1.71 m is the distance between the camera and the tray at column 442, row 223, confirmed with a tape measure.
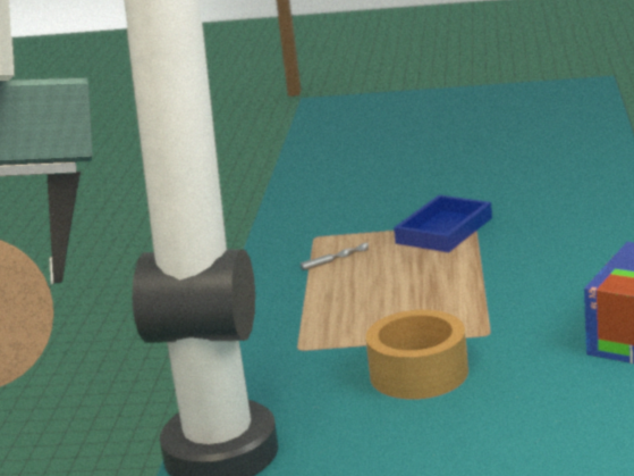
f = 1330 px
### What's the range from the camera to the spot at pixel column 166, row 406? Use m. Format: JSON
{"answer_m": 2.93}

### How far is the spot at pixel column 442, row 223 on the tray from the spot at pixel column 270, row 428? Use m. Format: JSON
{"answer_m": 0.55}

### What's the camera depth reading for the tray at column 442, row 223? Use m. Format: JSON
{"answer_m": 1.71}

